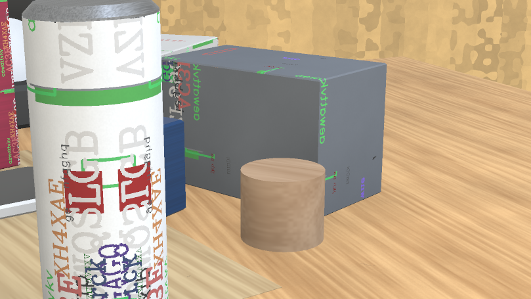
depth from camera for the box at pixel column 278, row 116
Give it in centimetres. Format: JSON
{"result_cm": 48.8}

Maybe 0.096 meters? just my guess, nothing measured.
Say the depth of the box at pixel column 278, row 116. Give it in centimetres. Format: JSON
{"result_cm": 48.8}

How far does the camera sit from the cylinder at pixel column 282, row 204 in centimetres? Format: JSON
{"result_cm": 43.6}

